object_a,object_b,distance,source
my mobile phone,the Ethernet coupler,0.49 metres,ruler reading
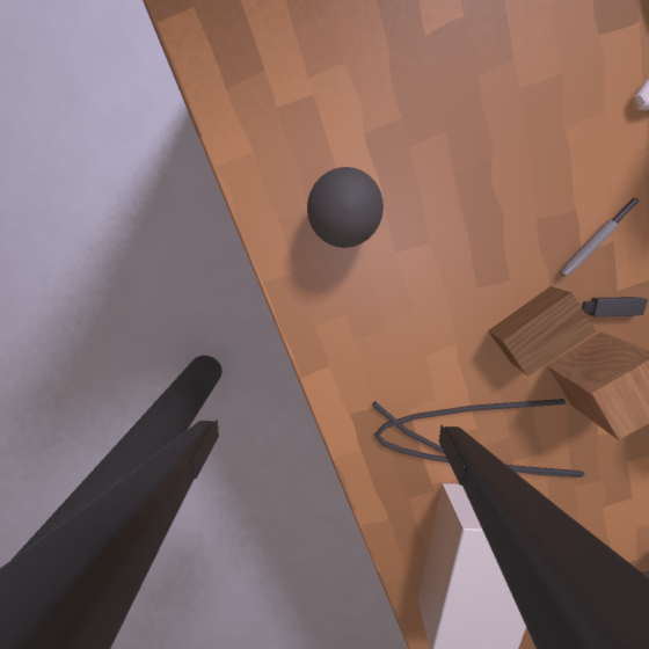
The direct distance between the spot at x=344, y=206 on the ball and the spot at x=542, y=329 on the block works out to 0.151 metres.
